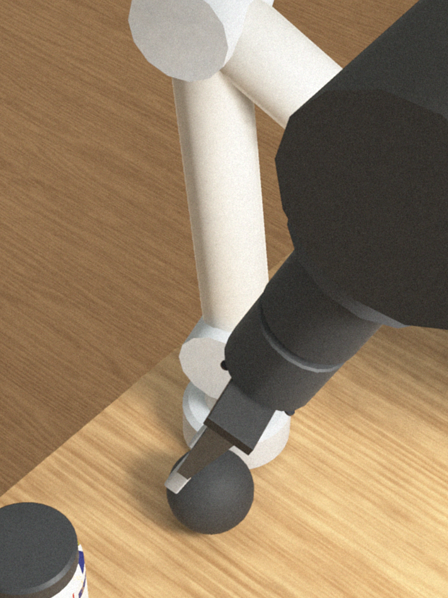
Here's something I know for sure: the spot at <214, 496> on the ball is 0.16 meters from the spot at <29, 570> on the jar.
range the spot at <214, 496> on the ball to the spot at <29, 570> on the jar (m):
0.16
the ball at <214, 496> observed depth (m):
0.81
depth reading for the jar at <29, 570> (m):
0.68
